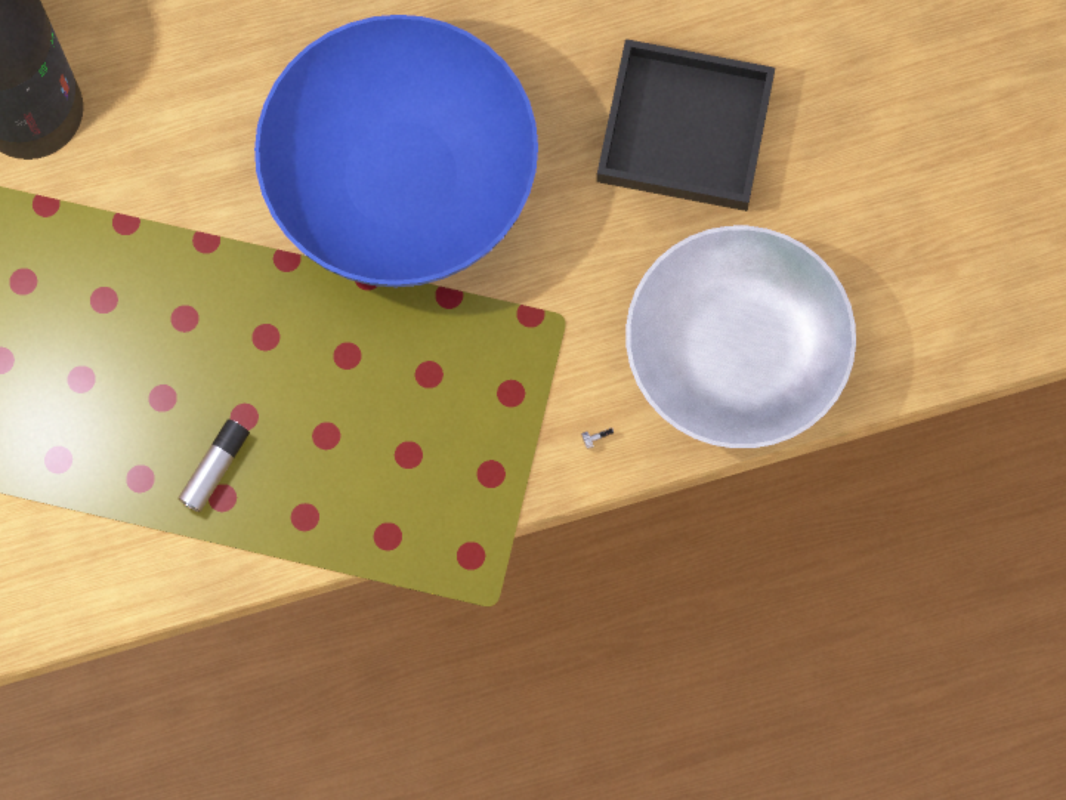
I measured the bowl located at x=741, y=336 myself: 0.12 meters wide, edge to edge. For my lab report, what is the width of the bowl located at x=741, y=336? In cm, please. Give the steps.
Physical span ≈ 12.0 cm (your figure)
No estimate is needed, so the answer is 12.0 cm.
